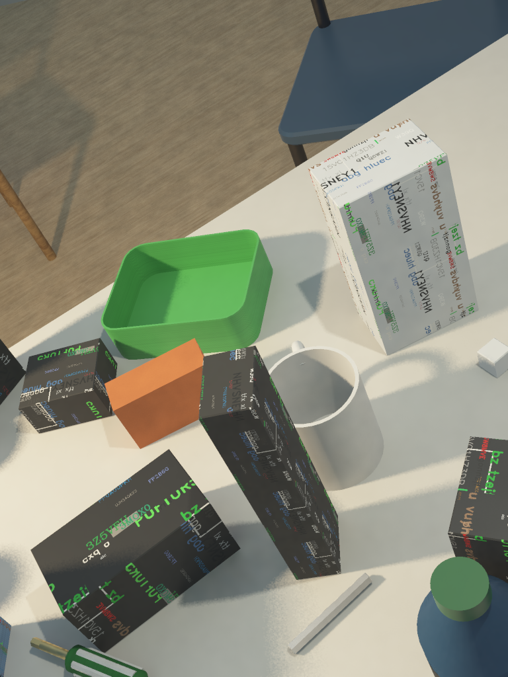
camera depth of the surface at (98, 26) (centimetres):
349
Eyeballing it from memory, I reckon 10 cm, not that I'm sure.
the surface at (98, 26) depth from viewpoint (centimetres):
349
